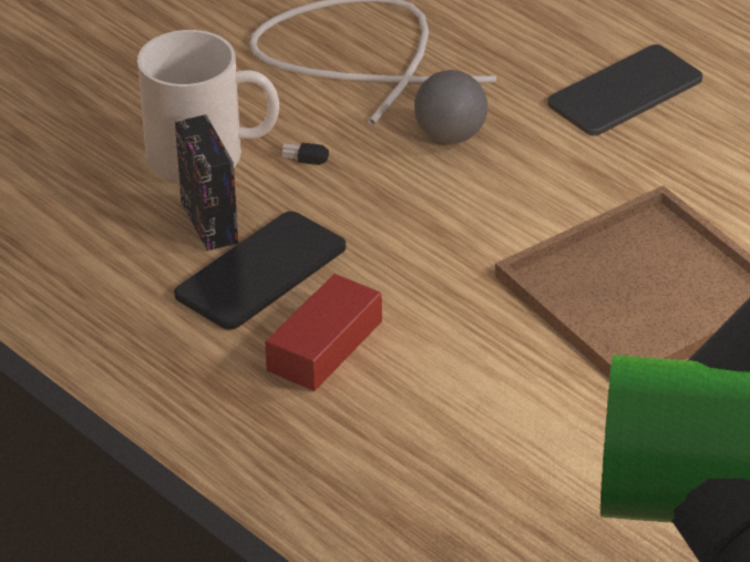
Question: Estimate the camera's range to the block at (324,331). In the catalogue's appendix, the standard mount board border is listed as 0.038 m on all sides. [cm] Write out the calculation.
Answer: True size ≈ 10.8 cm
Edges: (279, 376), (369, 287)
Size in pixels = √((369 − 279)² + (376 − 287)²) = 127 px
Focal length ≈ 2650 px
Distance from the camera = focal length × true size / size in pixels = 2650 × 10.8 / 127 = 225.4 cm
